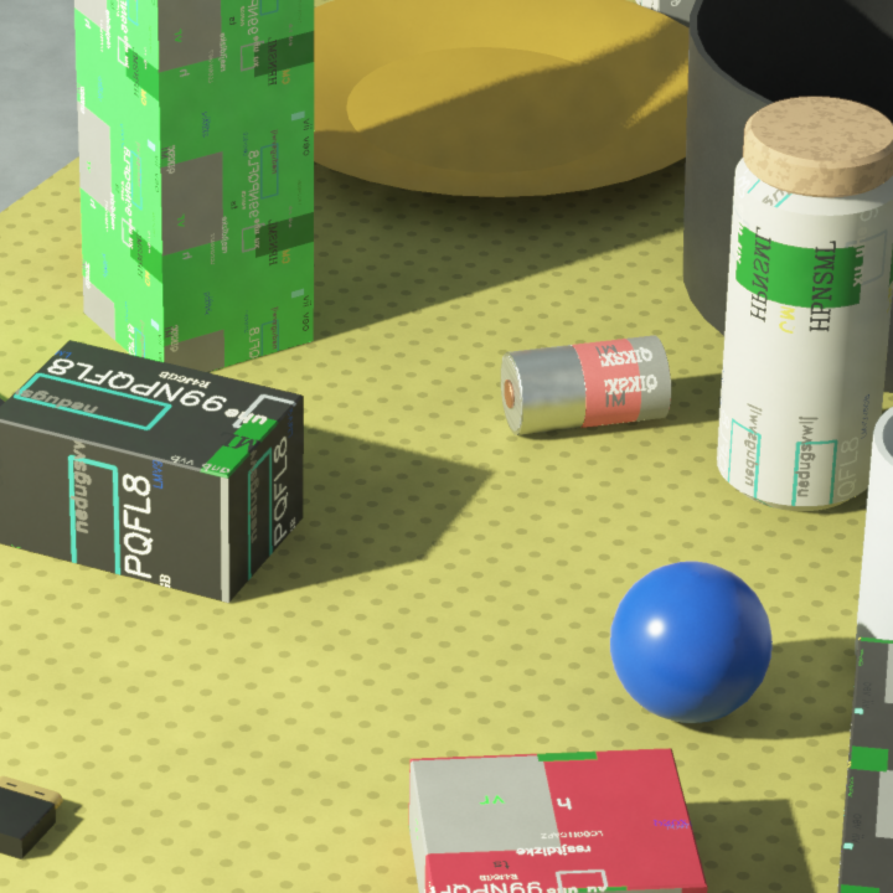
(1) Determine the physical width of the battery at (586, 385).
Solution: ~0.03 m
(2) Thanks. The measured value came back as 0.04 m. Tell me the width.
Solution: 0.04 m
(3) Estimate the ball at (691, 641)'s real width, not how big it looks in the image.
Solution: ~0.07 m
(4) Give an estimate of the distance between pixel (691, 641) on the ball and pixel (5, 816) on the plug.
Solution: ~0.3 m
